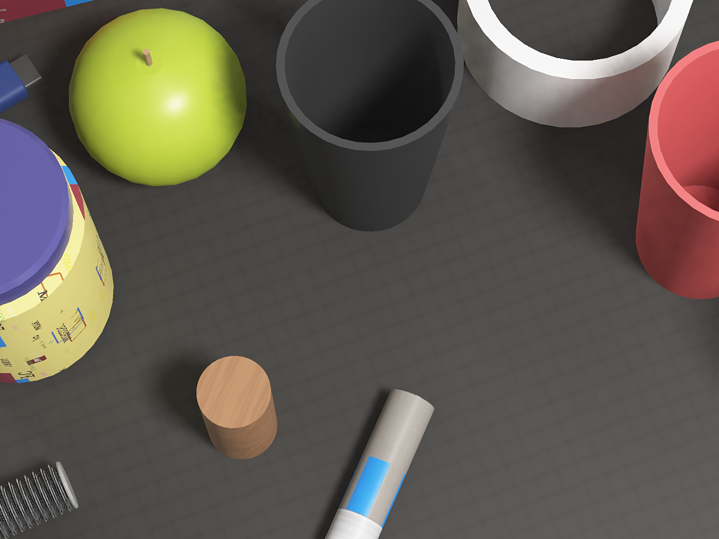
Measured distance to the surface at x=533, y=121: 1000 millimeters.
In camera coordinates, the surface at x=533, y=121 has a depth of 1000 millimeters.
